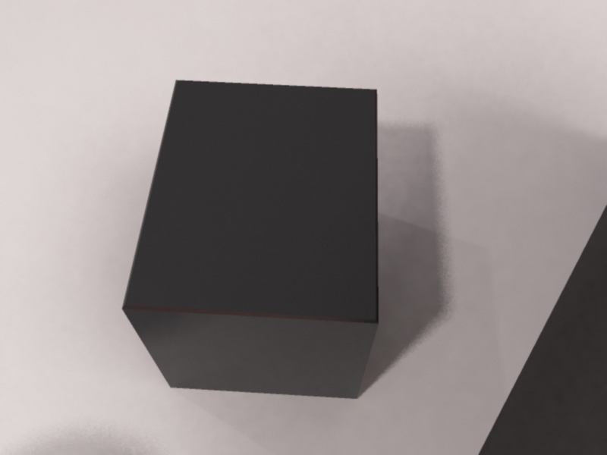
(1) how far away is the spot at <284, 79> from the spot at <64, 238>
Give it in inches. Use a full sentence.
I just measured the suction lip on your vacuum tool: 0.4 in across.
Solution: From the spot at <64, 238> to the spot at <284, 79> it is 5.4 in.
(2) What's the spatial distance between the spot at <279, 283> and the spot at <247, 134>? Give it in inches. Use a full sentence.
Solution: A straight line from the spot at <279, 283> to the spot at <247, 134> would be 2.2 in long.
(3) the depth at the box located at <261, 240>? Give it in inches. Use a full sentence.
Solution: Relative to the camera, the box located at <261, 240> sits at a depth of 7.1 in.
